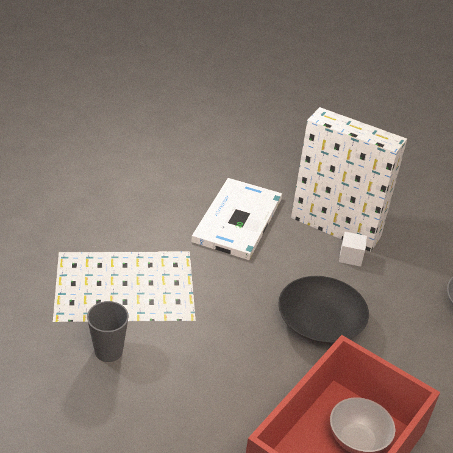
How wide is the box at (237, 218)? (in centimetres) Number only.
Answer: 15
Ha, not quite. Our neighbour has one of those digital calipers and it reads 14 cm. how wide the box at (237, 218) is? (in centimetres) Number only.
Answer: 14
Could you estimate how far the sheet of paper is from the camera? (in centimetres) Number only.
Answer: 173
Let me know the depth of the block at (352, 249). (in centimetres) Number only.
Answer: 176
